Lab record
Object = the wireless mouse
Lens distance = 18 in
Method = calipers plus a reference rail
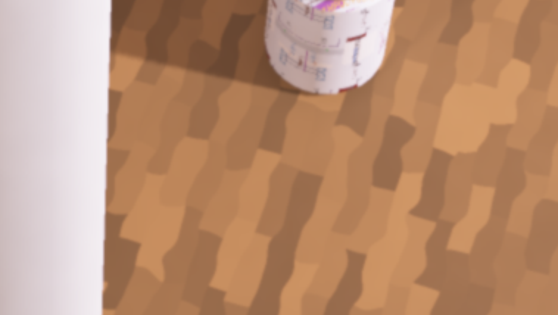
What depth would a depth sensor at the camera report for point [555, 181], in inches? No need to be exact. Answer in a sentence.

Point [555, 181] has a depth from the camera of 55 in.

